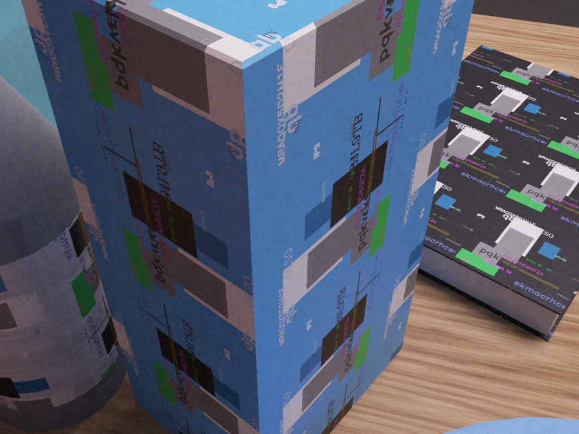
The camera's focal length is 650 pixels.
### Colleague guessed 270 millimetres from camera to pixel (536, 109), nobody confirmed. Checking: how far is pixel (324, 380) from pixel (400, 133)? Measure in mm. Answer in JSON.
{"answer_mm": 87}

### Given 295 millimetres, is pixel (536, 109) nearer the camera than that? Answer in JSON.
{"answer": false}

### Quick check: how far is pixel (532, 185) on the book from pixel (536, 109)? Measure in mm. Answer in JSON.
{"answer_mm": 72}

